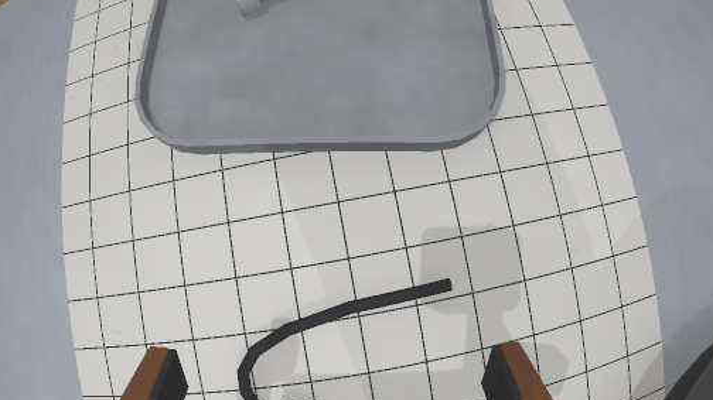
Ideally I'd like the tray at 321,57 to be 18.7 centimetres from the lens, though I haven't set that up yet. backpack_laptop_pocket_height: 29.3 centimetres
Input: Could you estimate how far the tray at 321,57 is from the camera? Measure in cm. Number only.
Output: 20.9
